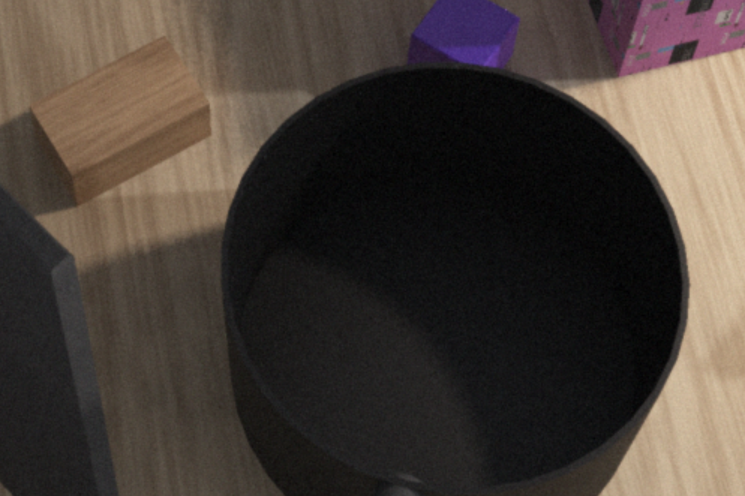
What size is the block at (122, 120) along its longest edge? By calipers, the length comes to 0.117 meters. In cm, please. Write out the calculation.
True size: about 11.7 cm (given)
There's nothing to calculate: the length is 11.7 cm.
